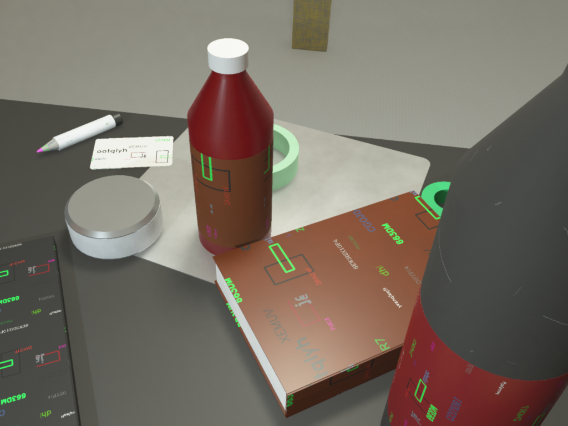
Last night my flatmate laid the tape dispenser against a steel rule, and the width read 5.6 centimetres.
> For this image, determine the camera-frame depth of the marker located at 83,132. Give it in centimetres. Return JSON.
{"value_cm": 64.9}
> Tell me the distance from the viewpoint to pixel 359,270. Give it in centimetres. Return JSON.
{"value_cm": 48.4}
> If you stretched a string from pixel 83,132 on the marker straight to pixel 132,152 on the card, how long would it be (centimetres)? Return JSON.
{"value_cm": 6.1}
